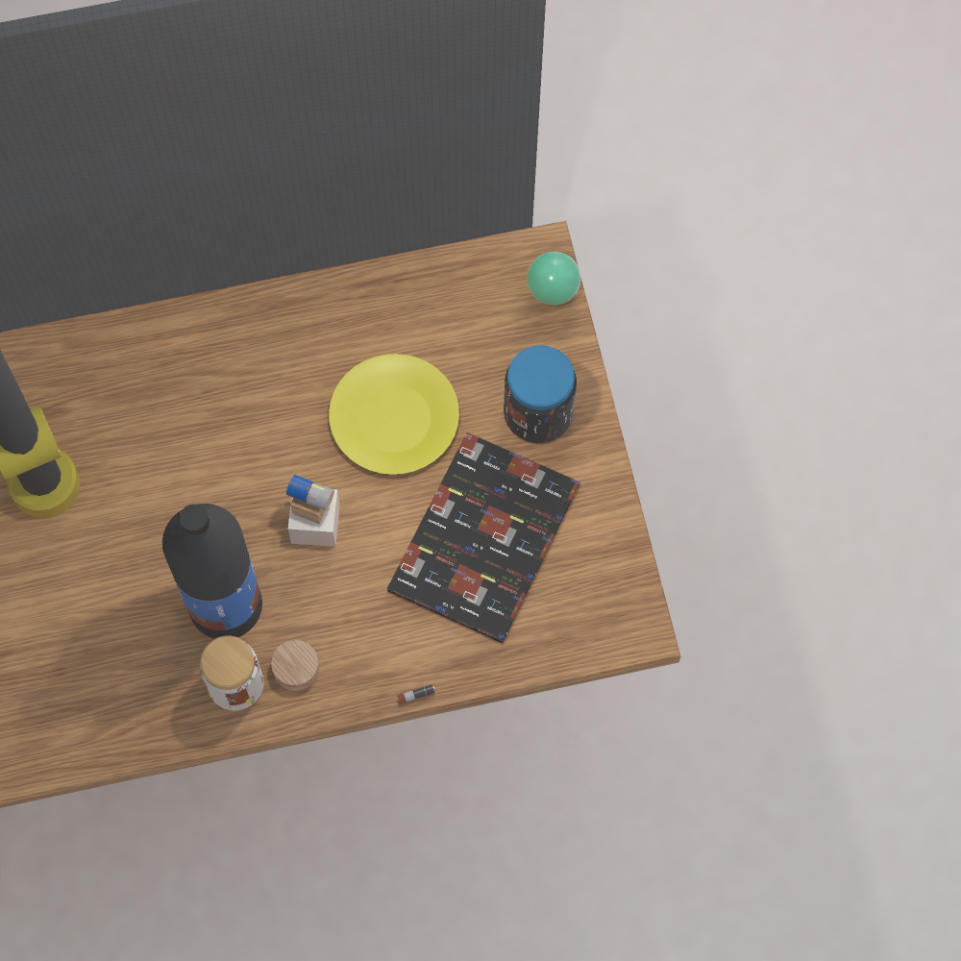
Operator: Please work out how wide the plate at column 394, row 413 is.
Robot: 0.16 m
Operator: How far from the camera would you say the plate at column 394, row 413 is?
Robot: 2.62 m
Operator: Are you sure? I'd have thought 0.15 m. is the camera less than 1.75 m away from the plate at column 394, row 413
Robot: no
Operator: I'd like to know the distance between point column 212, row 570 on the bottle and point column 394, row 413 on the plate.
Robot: 0.41 m
